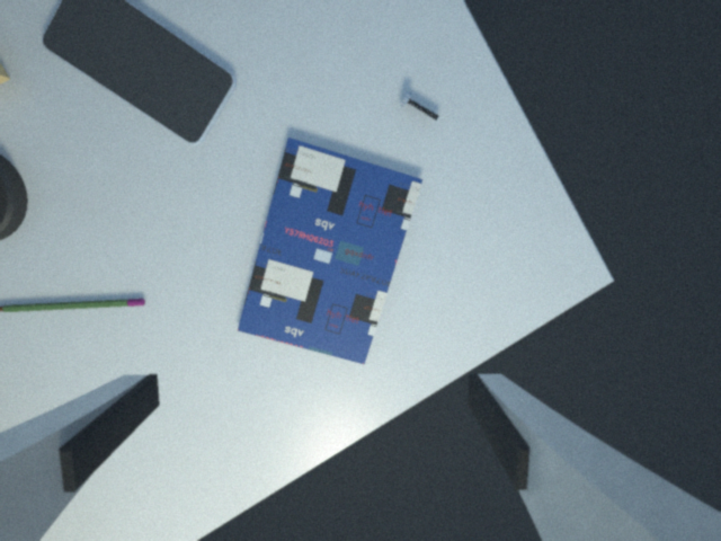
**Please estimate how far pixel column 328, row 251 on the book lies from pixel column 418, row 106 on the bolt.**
Around 6.2 inches, point to point.

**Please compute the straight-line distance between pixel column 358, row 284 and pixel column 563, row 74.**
My estimate is 41.2 inches.

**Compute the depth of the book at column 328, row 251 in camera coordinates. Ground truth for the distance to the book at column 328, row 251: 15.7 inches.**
It's 15.7 inches away.

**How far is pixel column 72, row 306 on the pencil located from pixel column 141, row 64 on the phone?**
Straight line: 9.2 inches.

